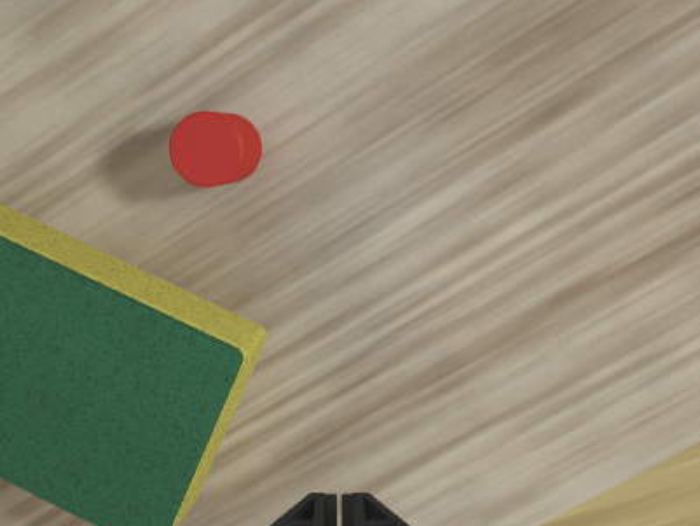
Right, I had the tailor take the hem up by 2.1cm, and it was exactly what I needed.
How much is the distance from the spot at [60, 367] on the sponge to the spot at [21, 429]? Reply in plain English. It's about 2.4cm.
